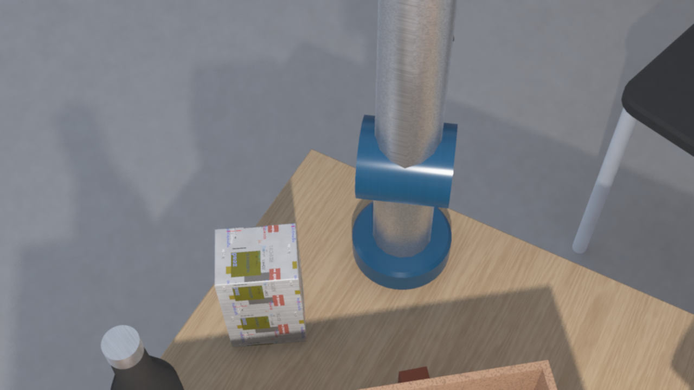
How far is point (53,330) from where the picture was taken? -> about 1.679 m
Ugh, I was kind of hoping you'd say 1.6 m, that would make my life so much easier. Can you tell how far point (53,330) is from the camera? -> about 1.679 m
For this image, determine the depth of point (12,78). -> about 2.055 m
